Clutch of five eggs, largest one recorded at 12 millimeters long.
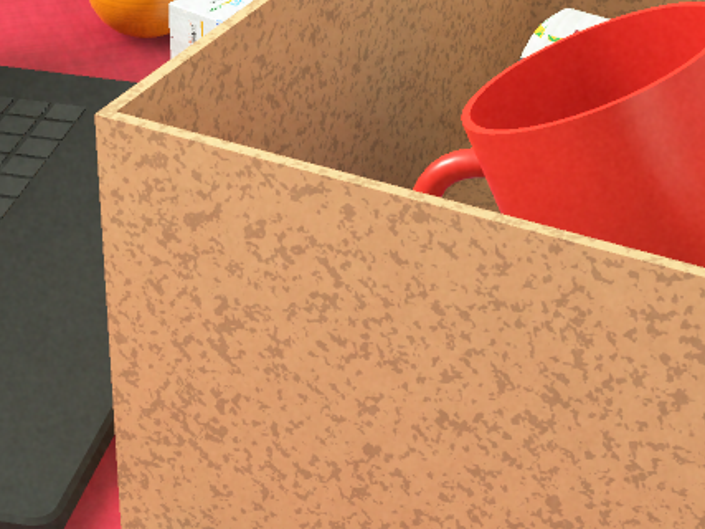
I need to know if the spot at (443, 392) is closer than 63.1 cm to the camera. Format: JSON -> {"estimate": true}
